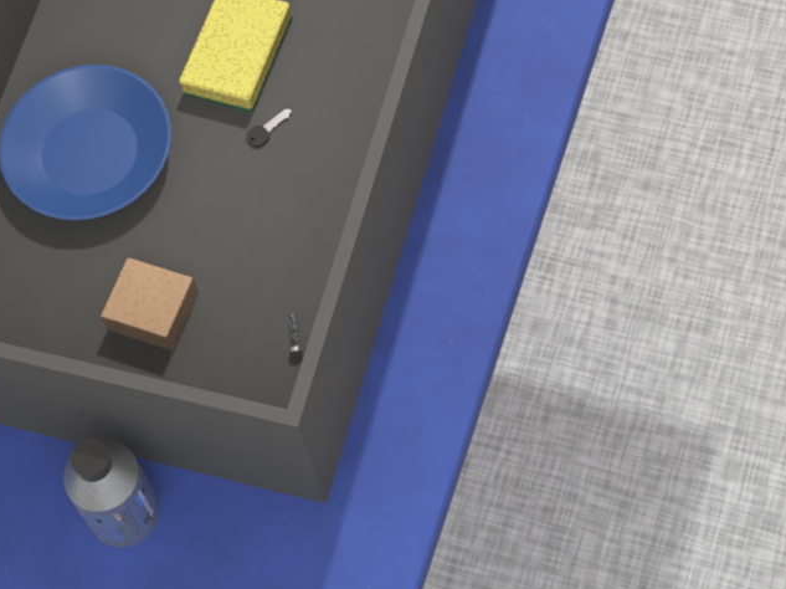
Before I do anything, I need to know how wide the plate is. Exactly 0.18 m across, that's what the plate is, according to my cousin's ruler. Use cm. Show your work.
Physical span = 18.0 cm (your figure)
No estimate is needed, so the answer is 18.0 cm.
